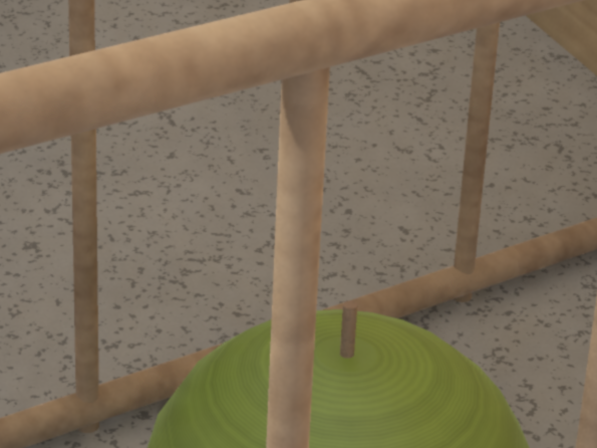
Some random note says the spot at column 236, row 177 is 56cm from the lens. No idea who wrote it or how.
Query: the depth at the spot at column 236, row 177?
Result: 51.9cm
